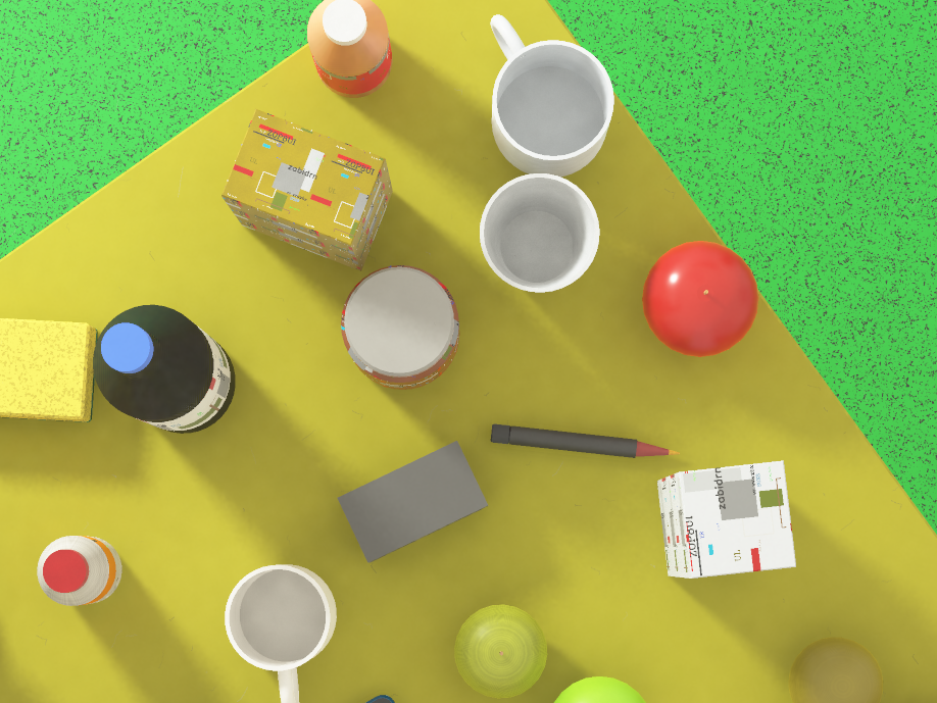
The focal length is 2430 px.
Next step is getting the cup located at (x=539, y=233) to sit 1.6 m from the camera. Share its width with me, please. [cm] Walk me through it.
Depth ≈ 173.1 cm
Edge pixels: (480, 233), (598, 233)
Span in the image = 598 - 480 = 118 px
Physical span = depth × span in the image / focal length = 173.1 × 118 / 2430 = 8.4 cm
